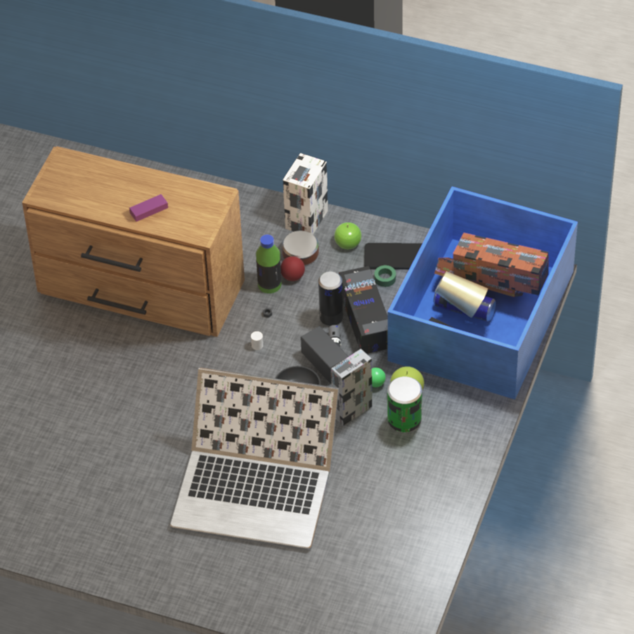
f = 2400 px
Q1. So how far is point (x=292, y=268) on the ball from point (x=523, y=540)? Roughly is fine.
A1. The direct distance between point (x=292, y=268) on the ball and point (x=523, y=540) works out to 3 ft.

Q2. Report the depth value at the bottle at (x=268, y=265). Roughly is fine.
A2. The bottle at (x=268, y=265) sits 18 ft from the camera.

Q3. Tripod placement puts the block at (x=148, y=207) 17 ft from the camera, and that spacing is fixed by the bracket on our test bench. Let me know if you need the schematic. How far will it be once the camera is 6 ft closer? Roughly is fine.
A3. That would be 11 ft.

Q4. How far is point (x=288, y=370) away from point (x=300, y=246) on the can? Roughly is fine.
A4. The straight-line distance between point (x=300, y=246) on the can and point (x=288, y=370) is 1 ft.

